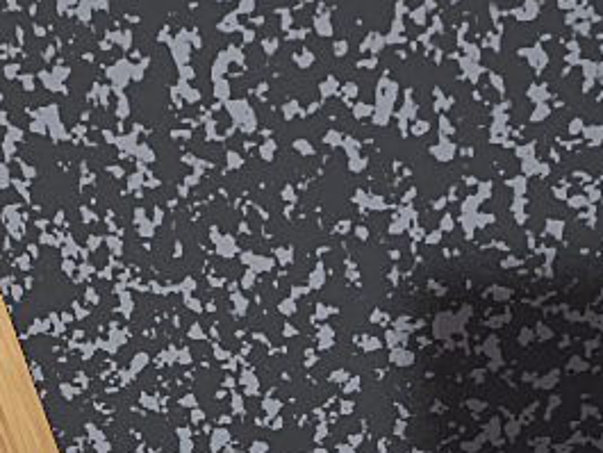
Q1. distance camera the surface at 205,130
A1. 0.141 meters.

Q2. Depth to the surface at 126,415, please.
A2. 0.153 meters.

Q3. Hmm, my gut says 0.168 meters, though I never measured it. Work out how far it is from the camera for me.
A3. 0.153 meters.

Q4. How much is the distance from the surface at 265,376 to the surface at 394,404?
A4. 0.027 meters.

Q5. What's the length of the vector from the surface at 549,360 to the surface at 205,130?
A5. 0.081 meters.

